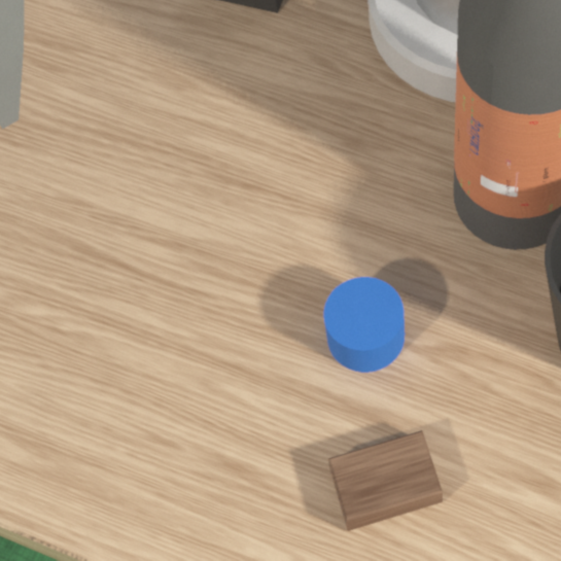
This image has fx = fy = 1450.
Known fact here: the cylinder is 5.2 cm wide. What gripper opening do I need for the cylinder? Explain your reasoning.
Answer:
Physical span = 5.2 cm (as stated)
Answer: 5.2 cm
